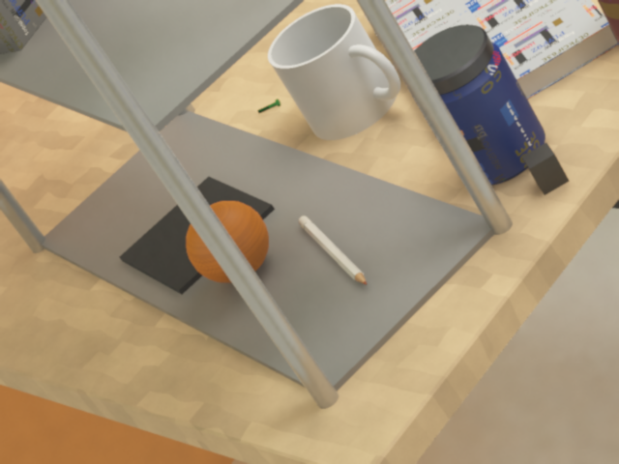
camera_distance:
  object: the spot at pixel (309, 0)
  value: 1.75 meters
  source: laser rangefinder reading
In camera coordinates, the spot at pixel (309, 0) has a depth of 1.75 meters.
